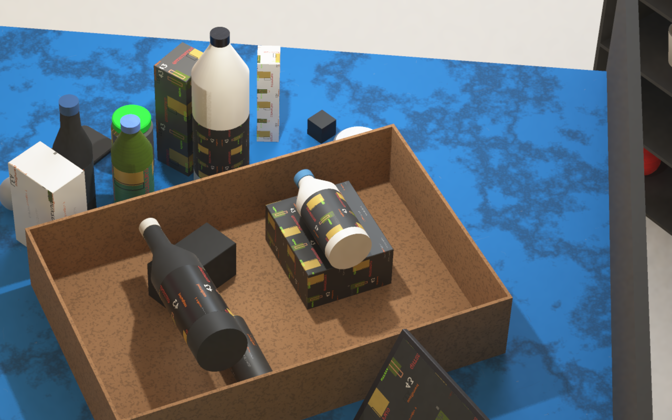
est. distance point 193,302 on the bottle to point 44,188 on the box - 0.3 metres.
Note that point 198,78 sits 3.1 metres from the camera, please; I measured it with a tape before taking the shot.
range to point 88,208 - 3.2 metres.
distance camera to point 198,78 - 3.1 metres.
